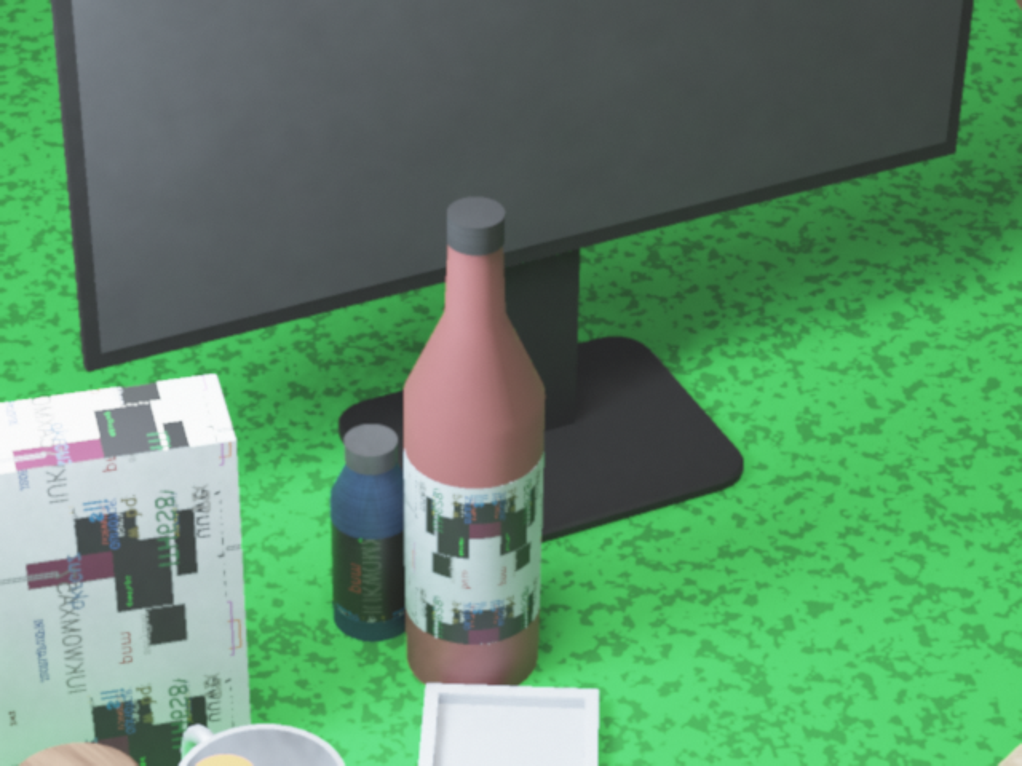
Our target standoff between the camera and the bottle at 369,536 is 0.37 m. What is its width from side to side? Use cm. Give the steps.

Distance ≈ 165.0 cm
Edges: (332, 534), (405, 532)
Span in pixels = √((405 − 332)² + (534 − 532)²) = 73 px
Focal length ≈ 2920 px
Physical span = distance × span in pixels / focal length = 165.0 × 73 / 2920 = 4.1 cm
